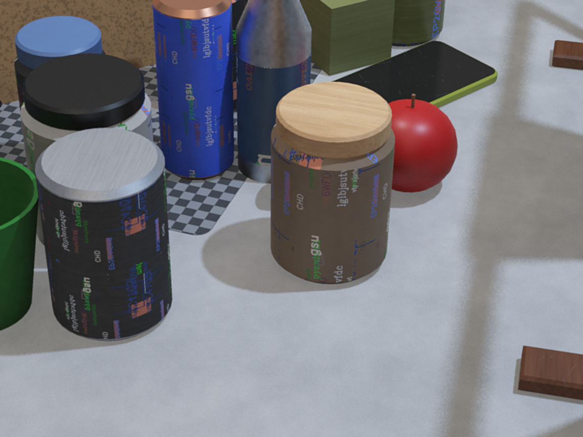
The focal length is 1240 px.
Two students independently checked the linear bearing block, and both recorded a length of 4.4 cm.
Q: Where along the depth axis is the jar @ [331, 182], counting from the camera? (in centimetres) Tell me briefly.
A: 74.2 cm or so.
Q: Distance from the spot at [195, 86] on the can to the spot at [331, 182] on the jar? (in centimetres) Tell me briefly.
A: 14.9 cm or so.
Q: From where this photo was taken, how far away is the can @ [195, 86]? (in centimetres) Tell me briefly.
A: Approximately 84 cm.
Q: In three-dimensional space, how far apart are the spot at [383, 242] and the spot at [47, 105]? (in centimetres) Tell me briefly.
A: Roughly 22.7 cm.
